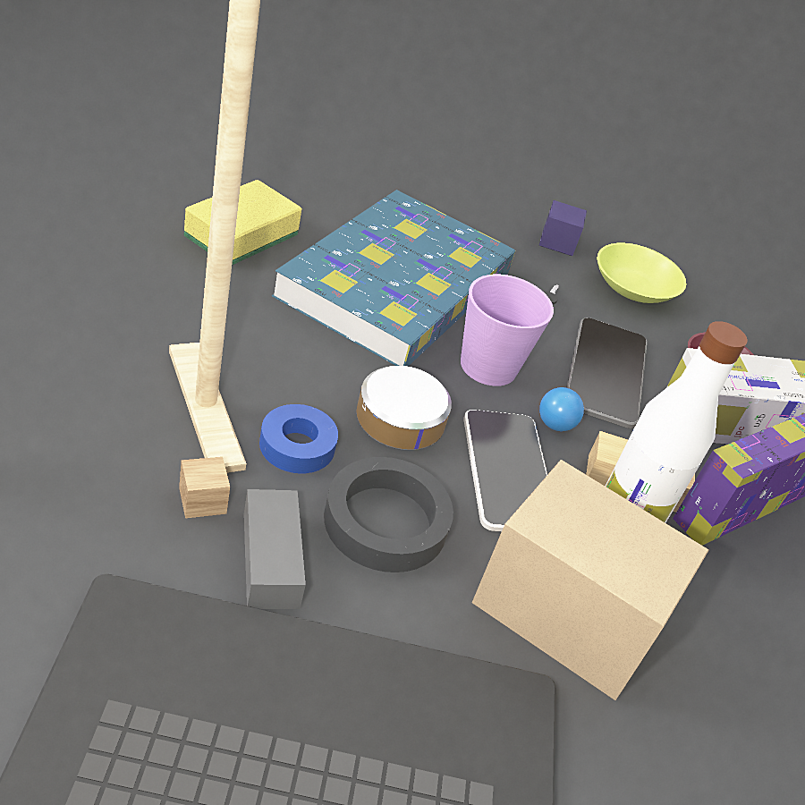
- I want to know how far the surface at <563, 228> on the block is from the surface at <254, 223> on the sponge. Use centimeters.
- Approx. 37.8 cm
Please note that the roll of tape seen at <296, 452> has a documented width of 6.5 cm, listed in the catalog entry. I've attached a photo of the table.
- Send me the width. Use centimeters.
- 6.5 cm
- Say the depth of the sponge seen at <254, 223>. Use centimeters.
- Approx. 105.1 cm
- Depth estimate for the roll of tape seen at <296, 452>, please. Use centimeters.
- Approx. 84.1 cm
